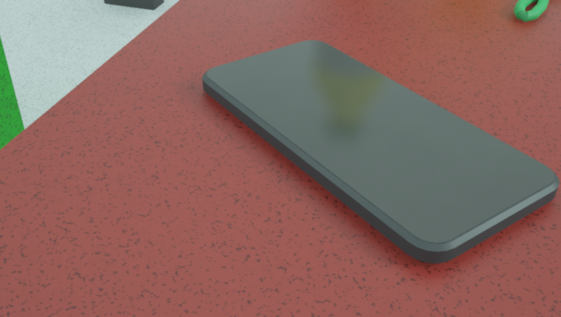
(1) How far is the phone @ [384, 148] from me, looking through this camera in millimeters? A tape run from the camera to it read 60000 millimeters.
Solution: 60000 millimeters can't be right. It looks like about 234 millimeters.
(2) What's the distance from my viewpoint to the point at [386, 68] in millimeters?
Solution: 306 millimeters.
